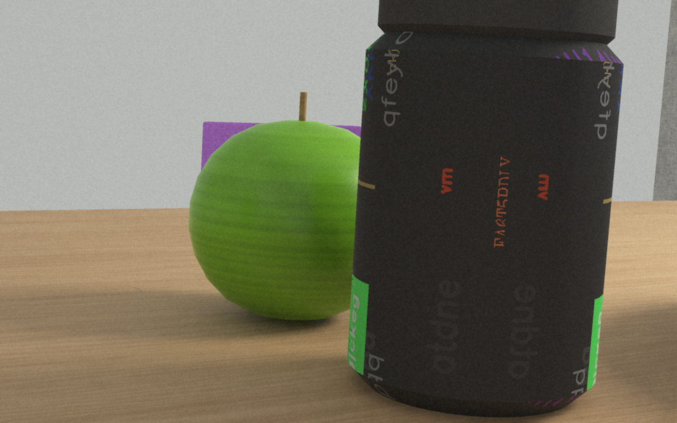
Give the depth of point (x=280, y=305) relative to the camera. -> 37.7cm
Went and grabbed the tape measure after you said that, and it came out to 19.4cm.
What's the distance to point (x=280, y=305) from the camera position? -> 19.4cm
